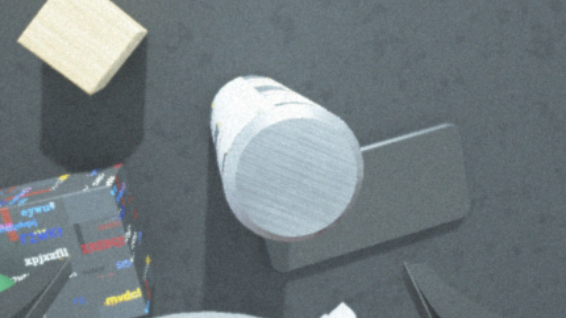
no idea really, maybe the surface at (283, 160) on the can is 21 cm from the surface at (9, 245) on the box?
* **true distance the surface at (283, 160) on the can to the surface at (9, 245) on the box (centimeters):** 16.9
